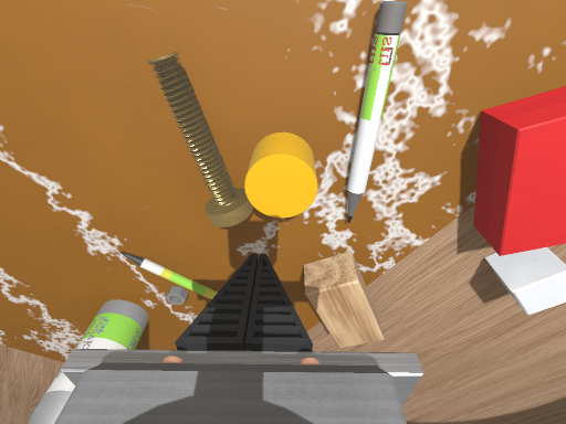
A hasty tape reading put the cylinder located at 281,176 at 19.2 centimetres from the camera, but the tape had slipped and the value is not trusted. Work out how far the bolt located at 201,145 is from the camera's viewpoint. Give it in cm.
around 15.5 centimetres

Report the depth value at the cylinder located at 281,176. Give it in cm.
around 15 centimetres

